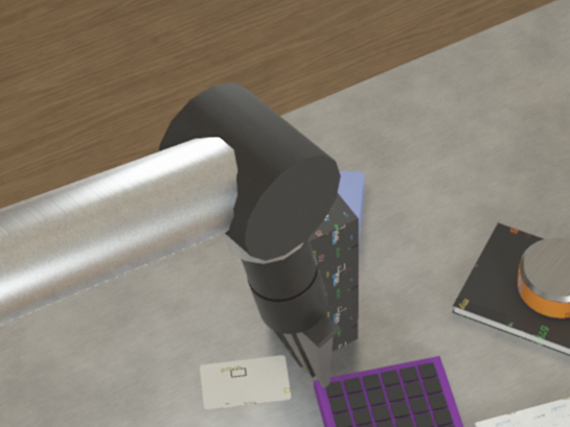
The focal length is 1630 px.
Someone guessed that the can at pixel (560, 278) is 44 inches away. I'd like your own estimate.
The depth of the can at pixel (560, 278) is 64.5 inches.
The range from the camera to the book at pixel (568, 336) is 64.3 inches.
